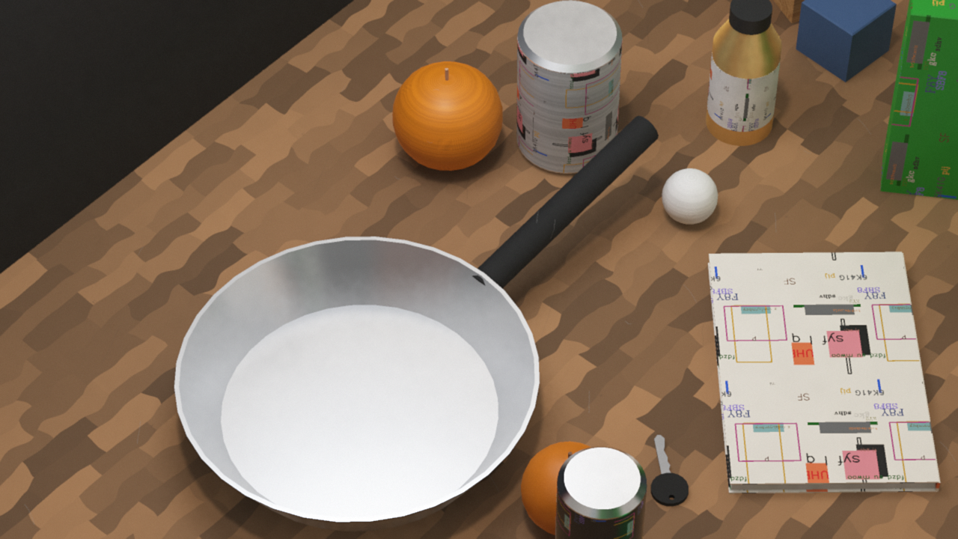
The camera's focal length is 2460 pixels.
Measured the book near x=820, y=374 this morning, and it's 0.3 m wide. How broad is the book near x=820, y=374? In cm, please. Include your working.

True span: about 30.0 cm, as given
No estimate is needed, so the answer is 30.0 cm.
